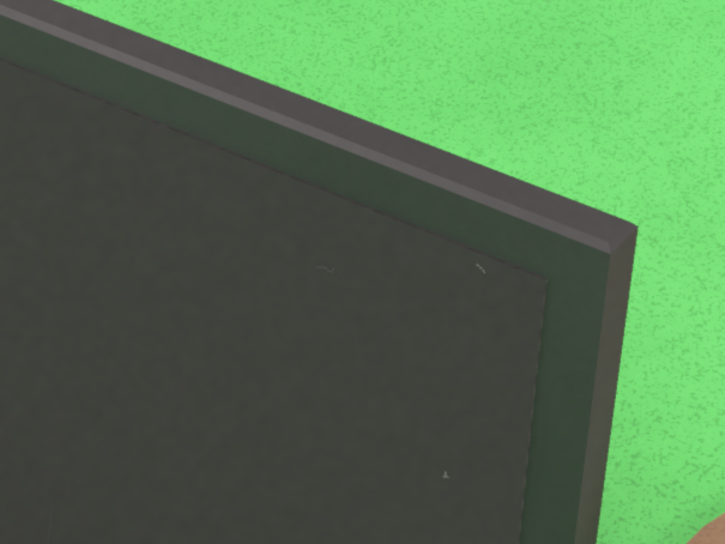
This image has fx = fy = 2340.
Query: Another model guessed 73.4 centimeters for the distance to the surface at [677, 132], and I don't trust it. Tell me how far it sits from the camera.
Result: 65.2 centimeters
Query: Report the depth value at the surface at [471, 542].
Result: 35.6 centimeters
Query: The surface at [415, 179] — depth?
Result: 32.7 centimeters
